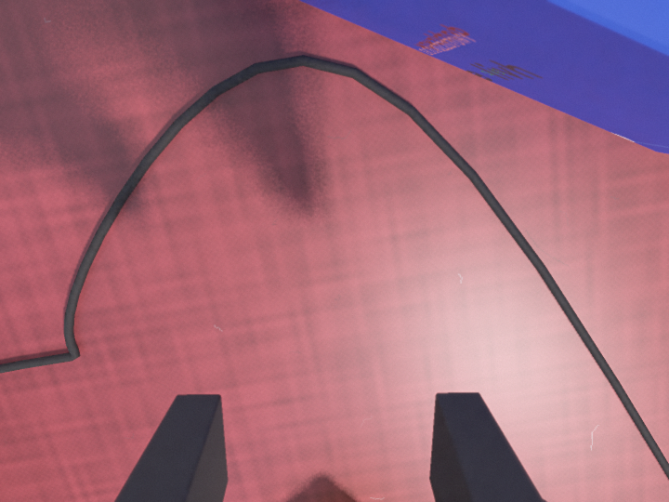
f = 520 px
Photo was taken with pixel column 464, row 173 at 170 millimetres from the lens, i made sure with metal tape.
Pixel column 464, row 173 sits 170 millimetres from the camera.
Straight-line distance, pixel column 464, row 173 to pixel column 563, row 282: 56 millimetres.
